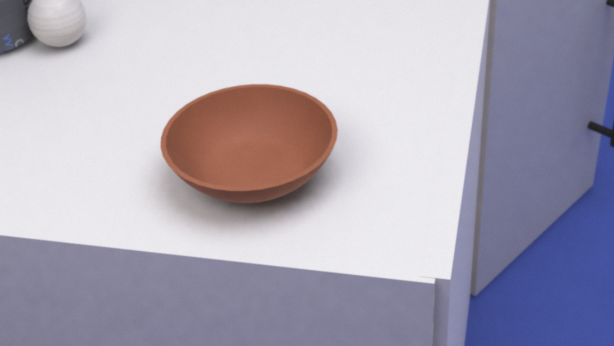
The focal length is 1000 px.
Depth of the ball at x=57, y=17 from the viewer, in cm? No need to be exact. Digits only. 67
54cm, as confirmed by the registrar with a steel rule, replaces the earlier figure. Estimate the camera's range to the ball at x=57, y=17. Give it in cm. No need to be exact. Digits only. 54
